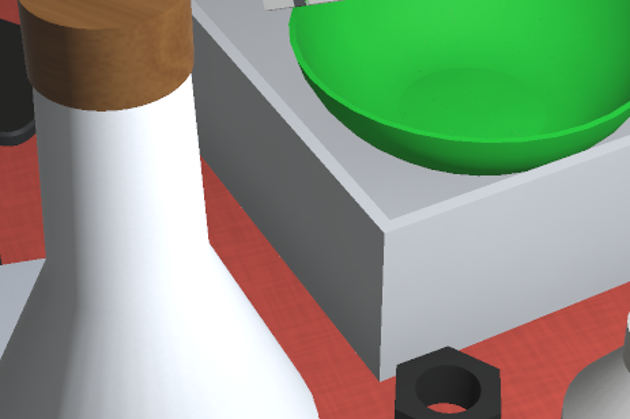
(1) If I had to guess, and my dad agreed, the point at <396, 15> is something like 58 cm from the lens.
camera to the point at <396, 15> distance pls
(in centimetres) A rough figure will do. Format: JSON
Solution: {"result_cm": 78}
